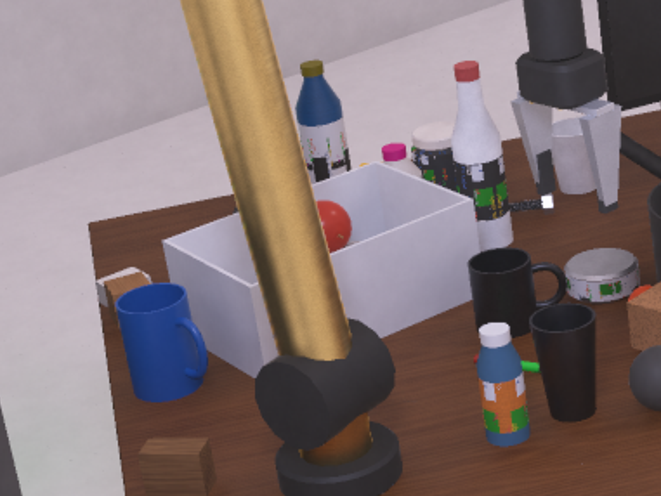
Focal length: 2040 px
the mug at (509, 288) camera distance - 2.2 meters
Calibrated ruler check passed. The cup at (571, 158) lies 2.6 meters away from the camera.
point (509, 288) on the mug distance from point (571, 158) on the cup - 0.4 meters
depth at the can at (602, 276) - 2.3 meters
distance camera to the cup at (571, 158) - 2.6 meters
